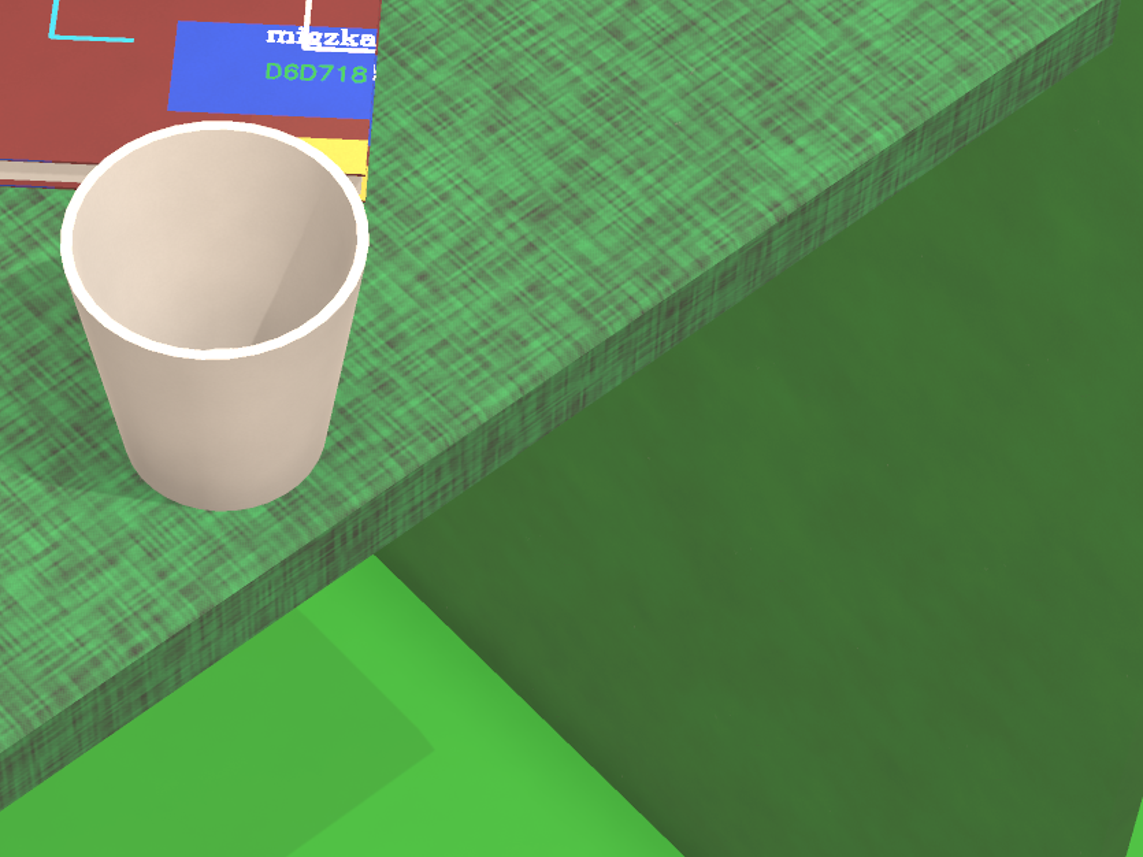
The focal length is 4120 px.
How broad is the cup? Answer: 2.9 inches
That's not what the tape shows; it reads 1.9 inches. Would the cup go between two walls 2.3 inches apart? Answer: yes
